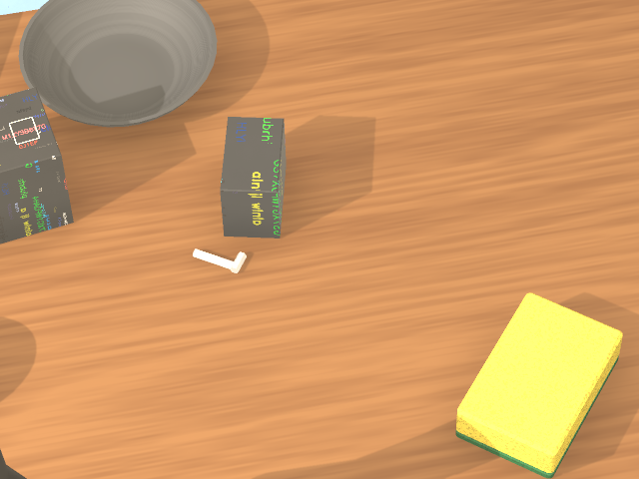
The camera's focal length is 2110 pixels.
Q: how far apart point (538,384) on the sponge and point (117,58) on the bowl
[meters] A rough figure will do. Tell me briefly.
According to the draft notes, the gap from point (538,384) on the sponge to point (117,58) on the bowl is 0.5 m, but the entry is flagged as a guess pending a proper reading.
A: Between point (538,384) on the sponge and point (117,58) on the bowl, the distance is 0.4 m.
